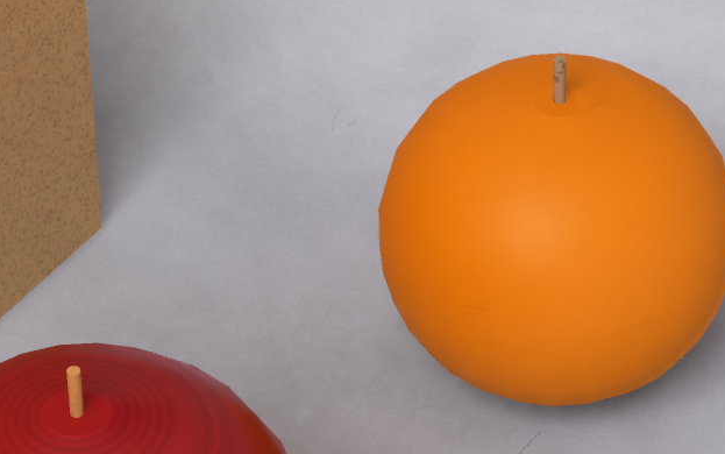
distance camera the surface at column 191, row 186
94.2 centimeters
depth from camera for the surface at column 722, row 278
86.4 centimeters
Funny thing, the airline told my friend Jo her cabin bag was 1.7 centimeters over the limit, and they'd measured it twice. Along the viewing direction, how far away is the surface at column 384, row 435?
88 centimeters
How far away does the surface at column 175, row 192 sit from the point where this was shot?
94 centimeters
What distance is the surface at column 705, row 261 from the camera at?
85.5 centimeters
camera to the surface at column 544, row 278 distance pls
84.2 centimeters
